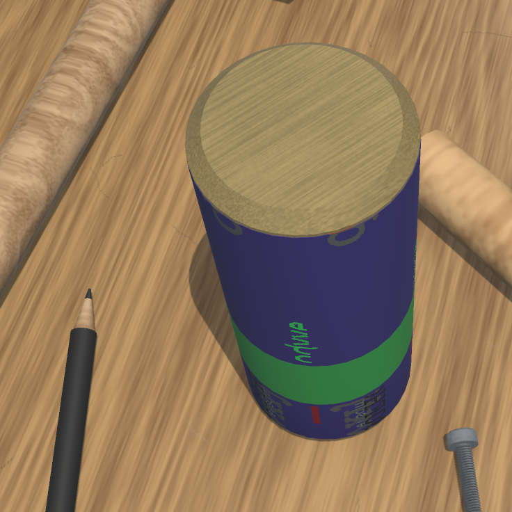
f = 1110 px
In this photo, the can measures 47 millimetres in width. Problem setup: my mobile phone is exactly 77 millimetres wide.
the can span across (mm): 47
